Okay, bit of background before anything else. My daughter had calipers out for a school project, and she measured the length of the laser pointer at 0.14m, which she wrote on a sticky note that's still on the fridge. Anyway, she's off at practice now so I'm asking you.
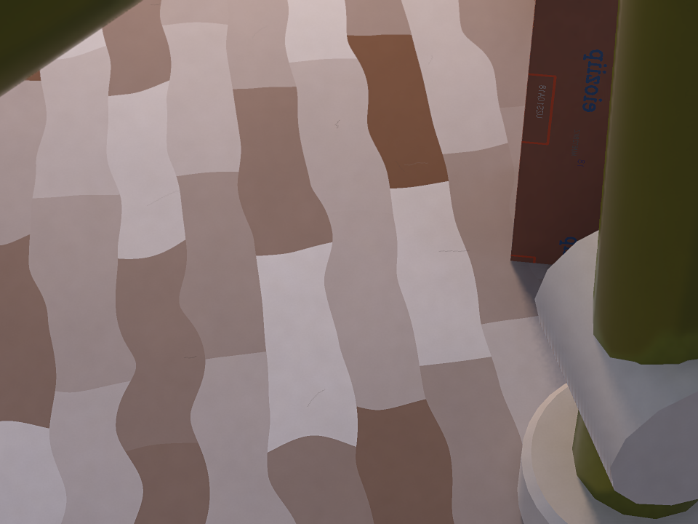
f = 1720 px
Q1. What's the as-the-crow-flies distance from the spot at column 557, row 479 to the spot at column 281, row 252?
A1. 0.21m

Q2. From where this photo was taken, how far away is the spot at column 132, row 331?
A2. 0.854m

